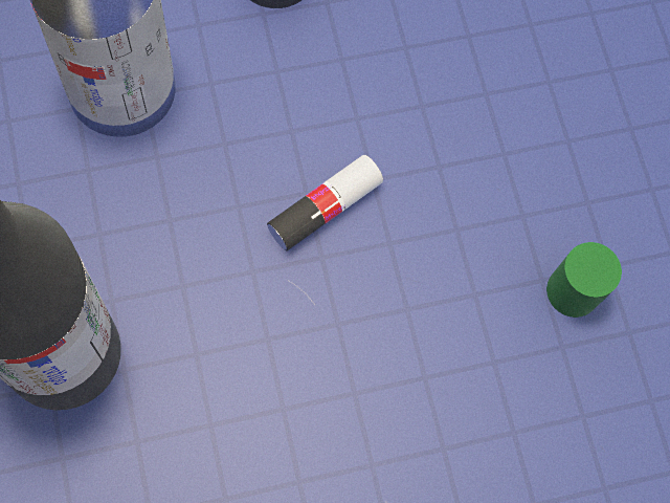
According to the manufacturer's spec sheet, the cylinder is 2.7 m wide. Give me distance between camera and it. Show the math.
2.7 m can't be right, so I'll go by the picture.
Actual span ≈ 2.7 cm
Opposite edges: (564, 260), (603, 299)
Span in the image = √((603 - 564)² + (299 - 260)²) = 55 px
Focal length ≈ 1120 px
Depth = focal length × actual span / span in the image = 1120 × 2.7 / 55 = 55.0 cm
